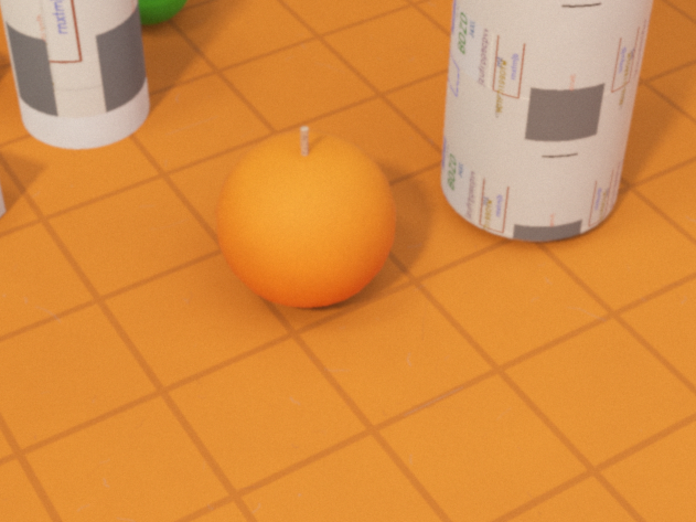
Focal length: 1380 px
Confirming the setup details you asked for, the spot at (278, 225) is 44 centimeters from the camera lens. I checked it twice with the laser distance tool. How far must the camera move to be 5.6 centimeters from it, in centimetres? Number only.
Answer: 38.4
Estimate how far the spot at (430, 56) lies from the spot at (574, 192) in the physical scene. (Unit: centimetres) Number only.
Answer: 13.2
